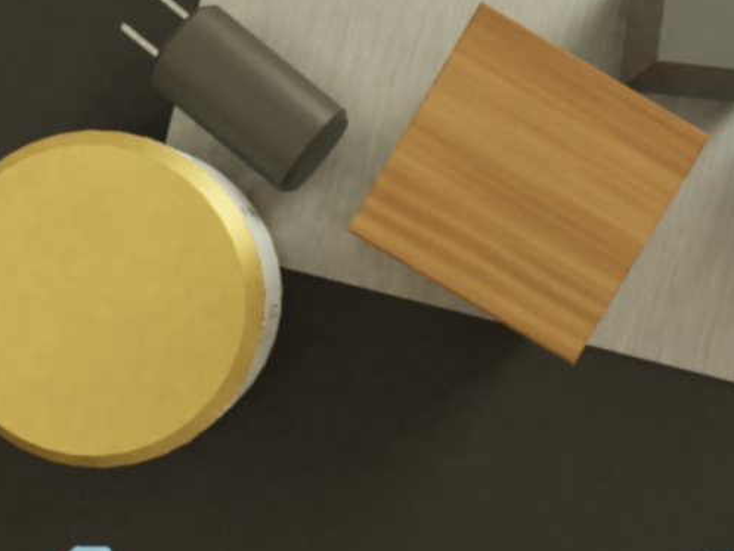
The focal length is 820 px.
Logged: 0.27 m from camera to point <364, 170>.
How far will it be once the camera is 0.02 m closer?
0.25 m
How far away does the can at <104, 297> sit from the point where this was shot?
0.235 m
